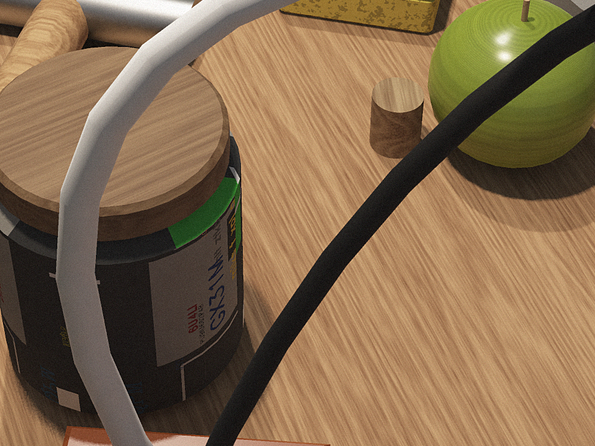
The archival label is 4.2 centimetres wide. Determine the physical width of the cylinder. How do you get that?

Distance ≈ 64.2 cm
Opposite edges: (370, 116), (421, 119)
Span in pixels = √((421 - 370)² + (119 - 116)²) = 51 px
Focal length ≈ 1610 px
Actual span = distance × span in pixels / focal length = 64.2 × 51 / 1610 = 2.0 cm
